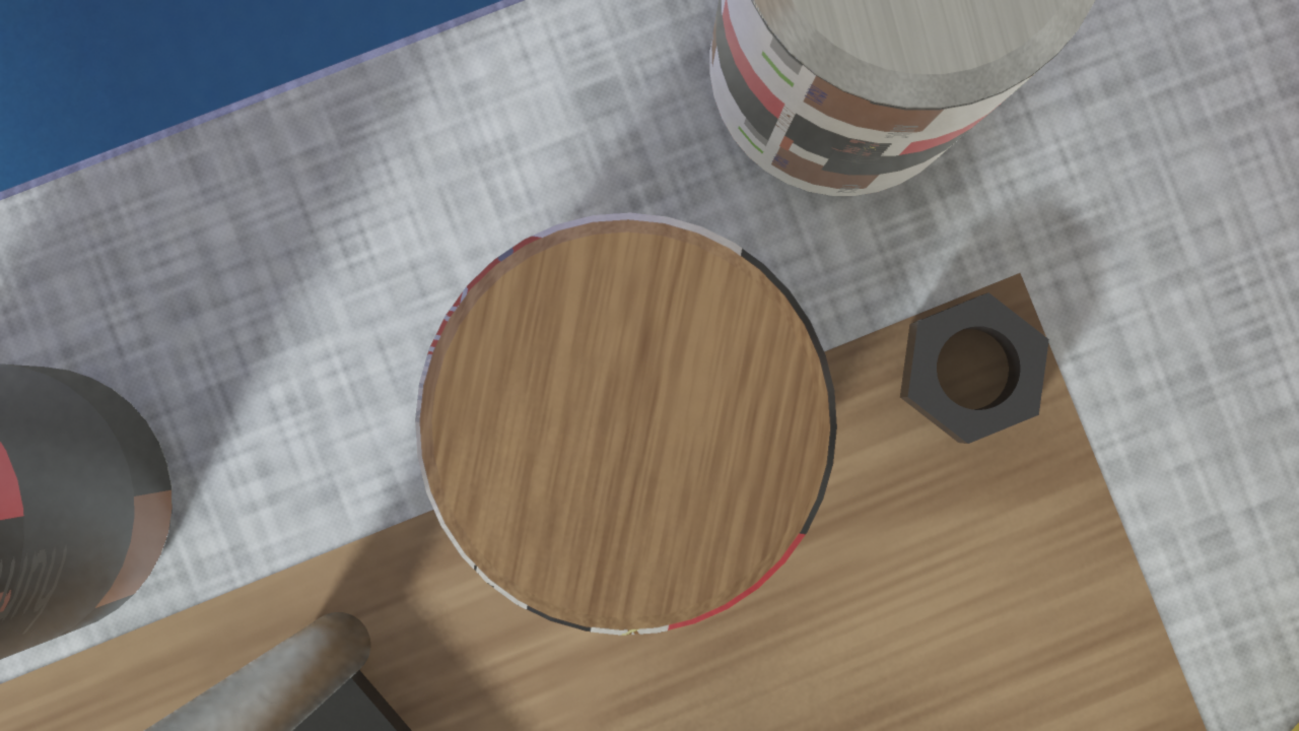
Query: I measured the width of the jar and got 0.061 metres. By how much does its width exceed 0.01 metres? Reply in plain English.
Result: That comes to 0.051 metres.
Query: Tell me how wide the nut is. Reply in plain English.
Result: 0.031 metres
